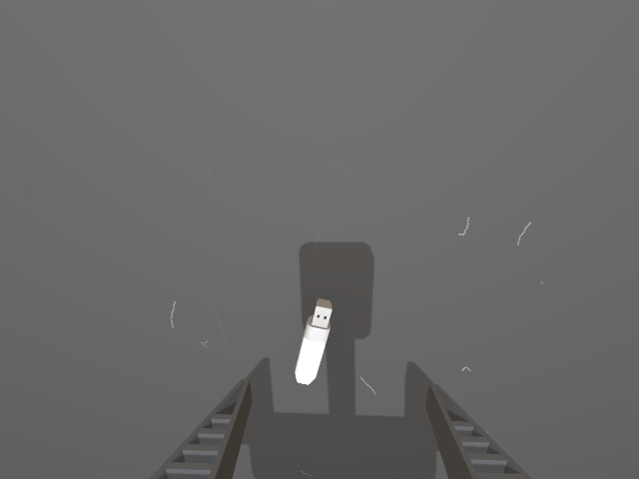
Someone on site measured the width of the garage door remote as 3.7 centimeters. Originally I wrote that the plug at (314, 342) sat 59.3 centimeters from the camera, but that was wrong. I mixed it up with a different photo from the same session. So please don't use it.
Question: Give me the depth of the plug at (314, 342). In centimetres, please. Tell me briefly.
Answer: Depth: 14.6 centimeters.

